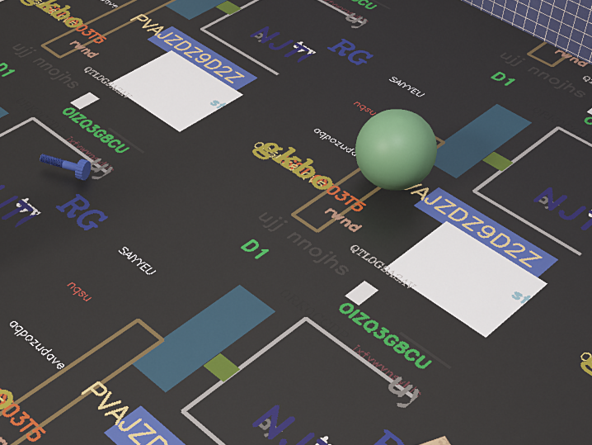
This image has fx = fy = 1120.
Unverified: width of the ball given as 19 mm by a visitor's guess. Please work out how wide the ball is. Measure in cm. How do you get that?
Depth ≈ 76.8 cm
Endpoints: (367, 121), (424, 177)
Apparent size = sqrt((424 - 367)^2 + (177 - 121)^2) = 80 px
Real size = depth * apparent size / focal length = 76.8 * 80 / 1120 = 5.5 cm
